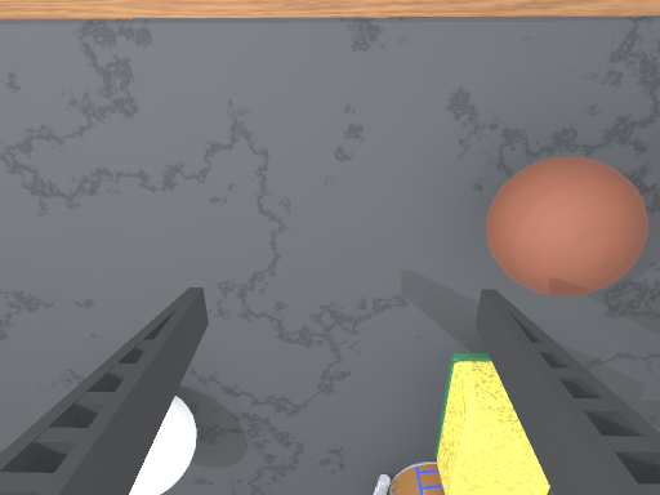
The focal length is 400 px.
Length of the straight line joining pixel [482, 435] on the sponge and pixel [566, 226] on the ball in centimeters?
12.3 cm
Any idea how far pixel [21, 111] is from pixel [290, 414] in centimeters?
21.3 cm
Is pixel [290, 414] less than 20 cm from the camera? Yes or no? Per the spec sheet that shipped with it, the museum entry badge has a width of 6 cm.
No
